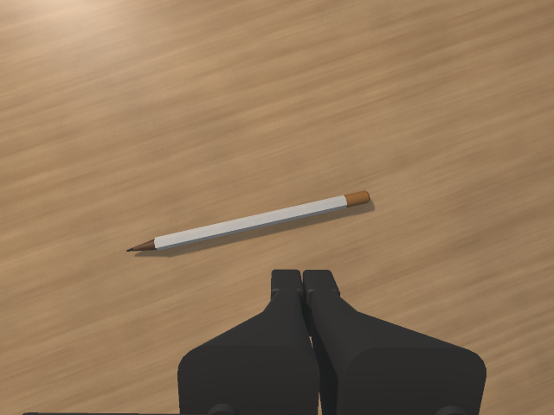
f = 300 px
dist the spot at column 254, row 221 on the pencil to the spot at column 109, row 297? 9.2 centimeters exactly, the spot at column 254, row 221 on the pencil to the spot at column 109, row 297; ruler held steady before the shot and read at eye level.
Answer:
9.2 centimeters
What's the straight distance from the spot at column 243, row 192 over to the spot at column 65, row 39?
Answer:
12.9 centimeters
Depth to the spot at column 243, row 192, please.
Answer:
17.4 centimeters
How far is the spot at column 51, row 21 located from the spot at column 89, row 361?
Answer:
19 centimeters
